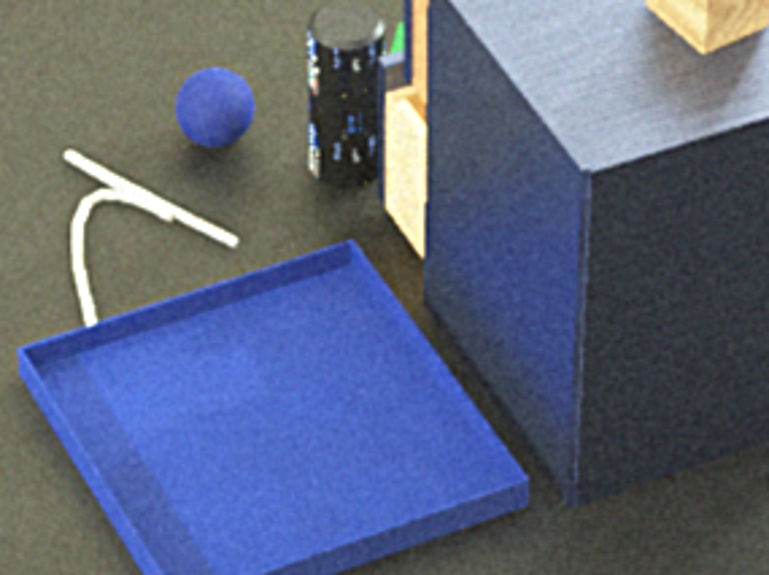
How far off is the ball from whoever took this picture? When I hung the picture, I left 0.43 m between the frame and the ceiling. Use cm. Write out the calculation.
Real size ≈ 5.4 cm
Opposite edges: (176, 107), (252, 107)
Size in the image = 252 - 176 = 76 px
Focal length ≈ 4240 px
Distance from the camera = focal length × real size / size in the image = 4240 × 5.4 / 76 = 301.3 cm
